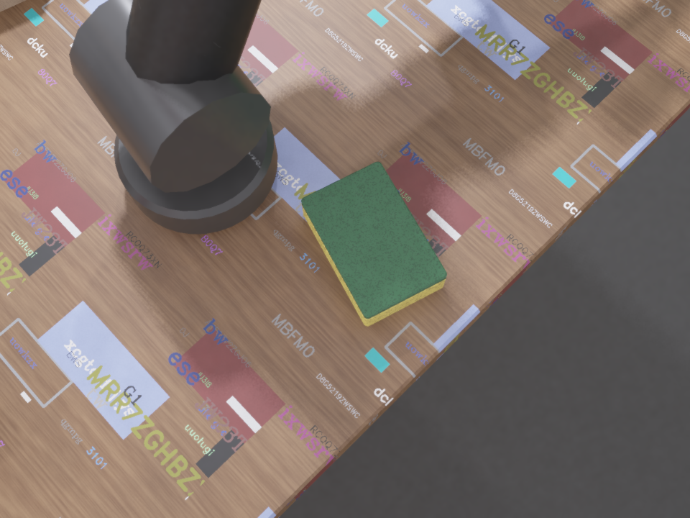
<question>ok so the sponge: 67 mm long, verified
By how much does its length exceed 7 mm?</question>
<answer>60 mm</answer>
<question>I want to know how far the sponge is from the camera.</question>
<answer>~376 mm</answer>
